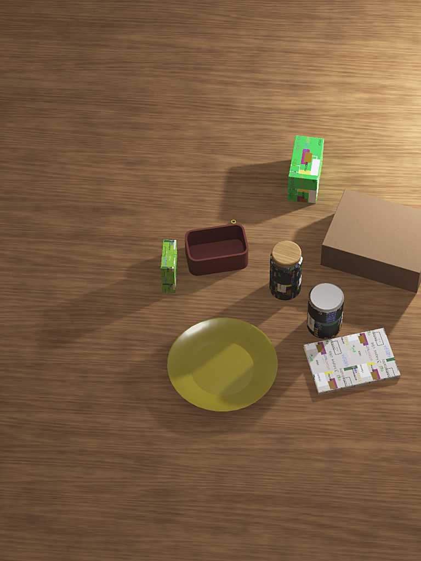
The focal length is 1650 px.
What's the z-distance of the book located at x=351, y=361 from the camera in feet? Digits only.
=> 11.3
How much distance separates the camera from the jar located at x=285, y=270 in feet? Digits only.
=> 11.4
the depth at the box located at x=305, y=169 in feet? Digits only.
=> 12
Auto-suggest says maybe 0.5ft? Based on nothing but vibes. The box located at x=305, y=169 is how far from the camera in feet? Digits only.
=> 12
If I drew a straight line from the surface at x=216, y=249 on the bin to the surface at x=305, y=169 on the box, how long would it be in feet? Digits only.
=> 0.9
